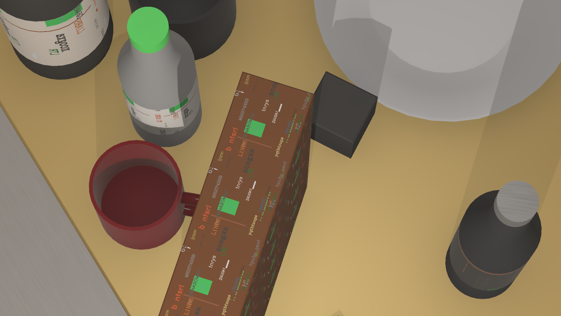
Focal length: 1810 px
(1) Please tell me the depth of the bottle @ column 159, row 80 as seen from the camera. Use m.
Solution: 1.4 meters.
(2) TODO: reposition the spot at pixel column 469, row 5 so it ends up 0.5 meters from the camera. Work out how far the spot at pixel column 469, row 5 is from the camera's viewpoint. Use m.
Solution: 1.5 meters.
